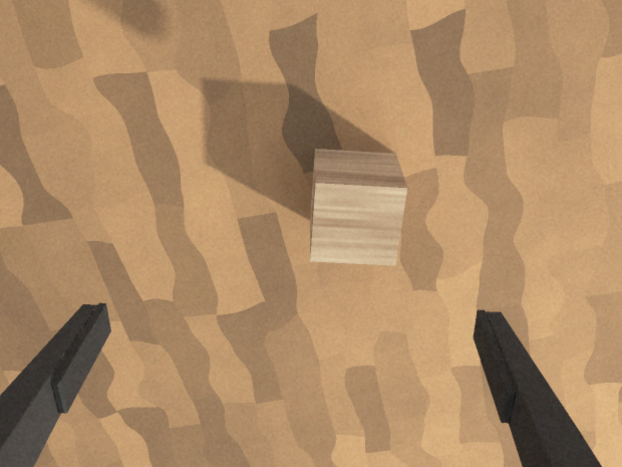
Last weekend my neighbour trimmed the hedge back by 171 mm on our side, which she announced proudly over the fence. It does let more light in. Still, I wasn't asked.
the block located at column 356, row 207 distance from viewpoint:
192 mm
